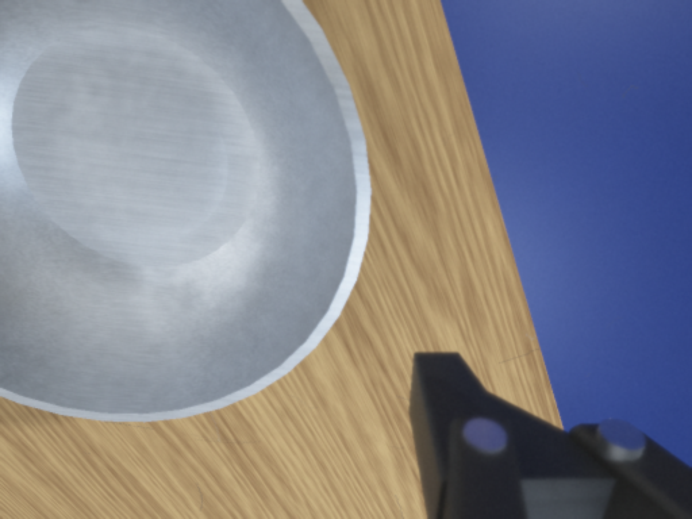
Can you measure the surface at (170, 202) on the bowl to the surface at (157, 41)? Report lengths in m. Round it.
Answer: ~0.04 meters.
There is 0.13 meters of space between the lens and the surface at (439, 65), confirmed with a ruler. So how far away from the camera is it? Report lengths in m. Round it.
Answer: 0.13 meters.
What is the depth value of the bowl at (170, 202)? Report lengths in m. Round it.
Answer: ~0.14 meters.
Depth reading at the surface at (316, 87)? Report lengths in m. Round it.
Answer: ~0.1 meters.
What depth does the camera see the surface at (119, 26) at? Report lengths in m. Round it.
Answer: ~0.12 meters.
